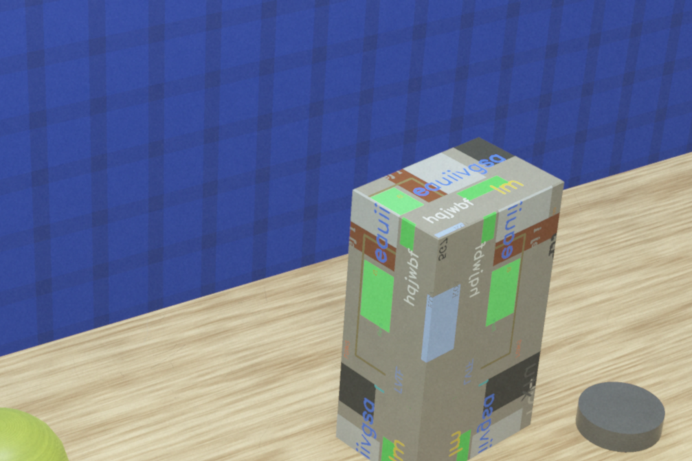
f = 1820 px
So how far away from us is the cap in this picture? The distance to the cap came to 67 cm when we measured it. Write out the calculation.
Distance = 67.0 cm (as stated)
Answer: 67.0 cm
